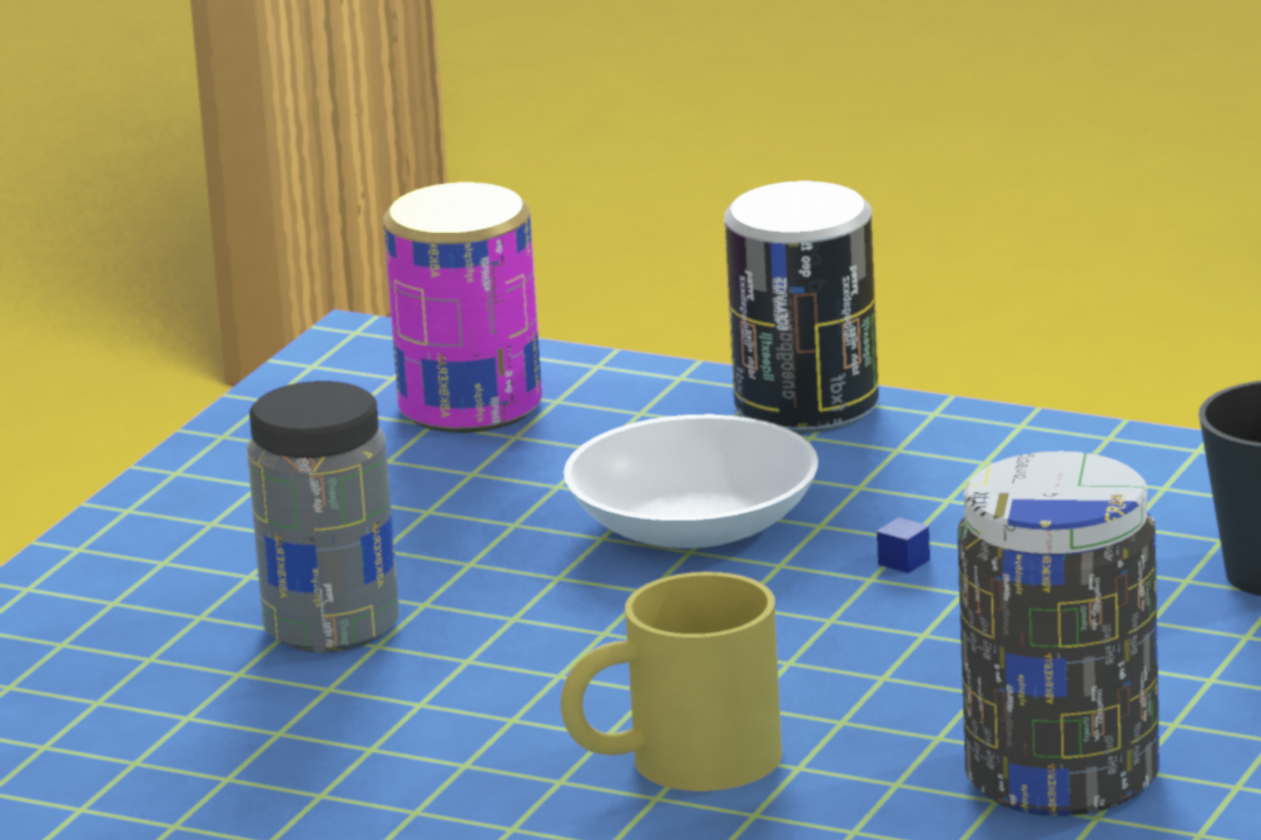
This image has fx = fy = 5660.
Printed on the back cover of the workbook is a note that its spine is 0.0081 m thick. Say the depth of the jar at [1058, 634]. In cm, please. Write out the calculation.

True size ≈ 15.8 cm
Edges: (1054, 452), (1062, 815)
Size in the image = √((1062 − 1054)² + (815 − 452)²) = 363 px
Depth = focal length × true size ÷ size in the image = 5660 × 15.8 ÷ 363 = 246.4 cm
